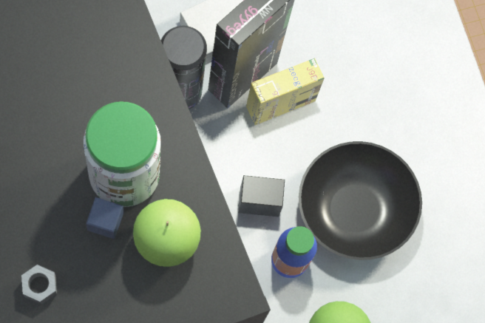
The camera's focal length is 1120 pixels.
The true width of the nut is 1.3 inches.
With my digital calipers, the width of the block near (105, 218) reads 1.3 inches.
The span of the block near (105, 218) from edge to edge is 1.3 inches.
